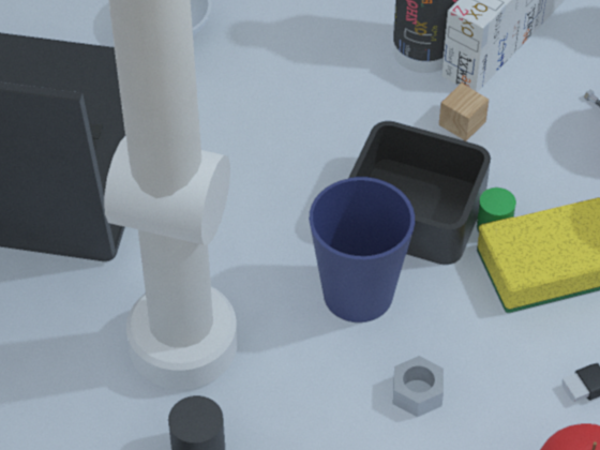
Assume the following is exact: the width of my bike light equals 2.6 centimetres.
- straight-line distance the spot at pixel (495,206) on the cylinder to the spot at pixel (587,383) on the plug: 17.4 centimetres.
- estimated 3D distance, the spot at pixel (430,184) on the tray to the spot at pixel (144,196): 36.1 centimetres.
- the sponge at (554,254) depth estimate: 135.5 centimetres.
